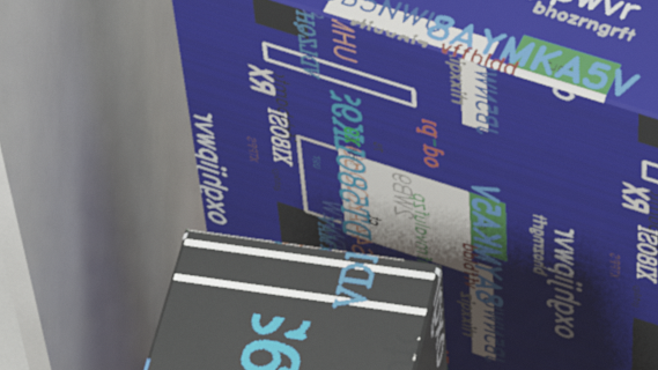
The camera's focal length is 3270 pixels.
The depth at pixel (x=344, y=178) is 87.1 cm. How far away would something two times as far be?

174.2 cm

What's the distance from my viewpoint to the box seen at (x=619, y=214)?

roughly 83 cm

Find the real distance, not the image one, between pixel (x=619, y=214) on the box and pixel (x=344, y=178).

roughly 8.1 cm

